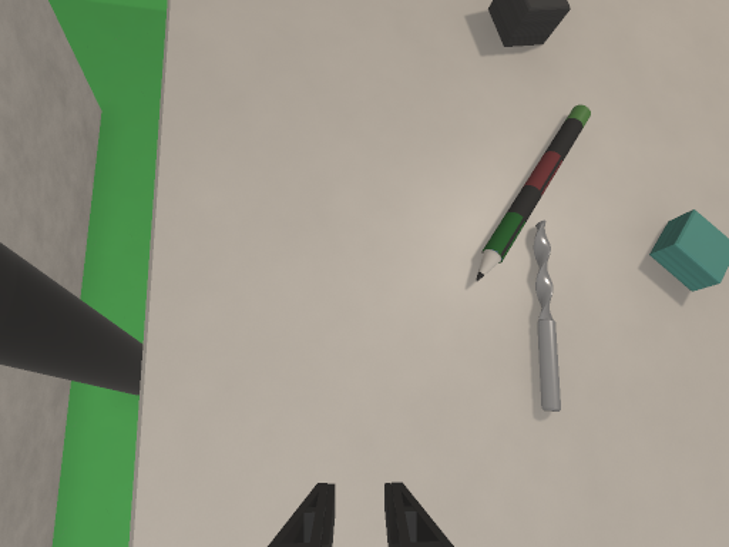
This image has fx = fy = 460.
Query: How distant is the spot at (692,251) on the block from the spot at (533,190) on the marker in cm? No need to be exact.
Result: About 10 centimetres
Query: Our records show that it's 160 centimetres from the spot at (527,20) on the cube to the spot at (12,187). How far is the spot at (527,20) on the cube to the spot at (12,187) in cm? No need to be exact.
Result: 160 centimetres
